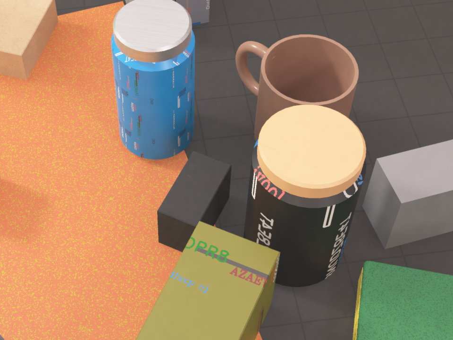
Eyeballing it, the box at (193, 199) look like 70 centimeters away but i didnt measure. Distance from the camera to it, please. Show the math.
Real size ≈ 7.9 cm
Endpoints: (168, 246), (219, 161)
Size in the image = √((219 − 168)² + (246 − 161)²) = 99 px
Focal length ≈ 850 px
Depth = focal length × real size ÷ size in the image = 850 × 7.9 ÷ 99 = 67.8 cm
